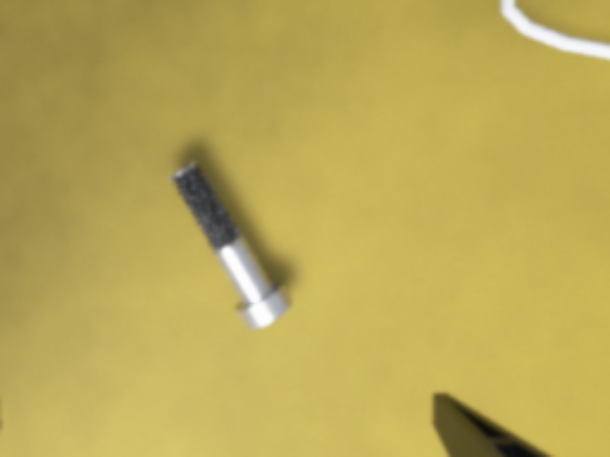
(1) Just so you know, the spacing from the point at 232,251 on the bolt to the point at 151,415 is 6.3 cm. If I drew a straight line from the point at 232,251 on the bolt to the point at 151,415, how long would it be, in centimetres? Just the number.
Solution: 6.3
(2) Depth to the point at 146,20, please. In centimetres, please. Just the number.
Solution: 23.9
